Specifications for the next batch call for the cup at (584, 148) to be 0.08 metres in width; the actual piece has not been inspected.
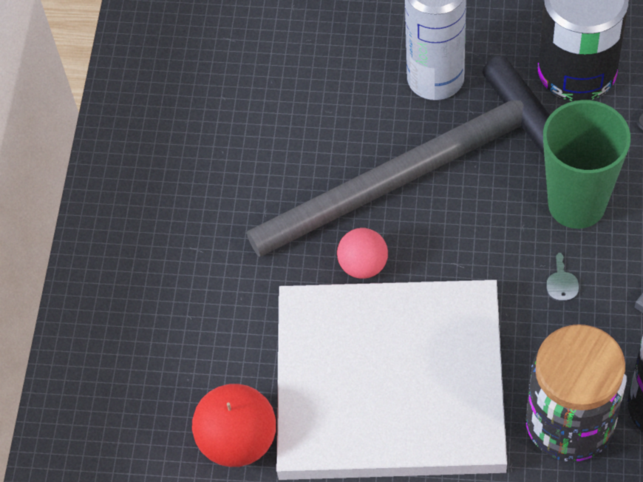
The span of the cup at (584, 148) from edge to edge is 0.06 metres.
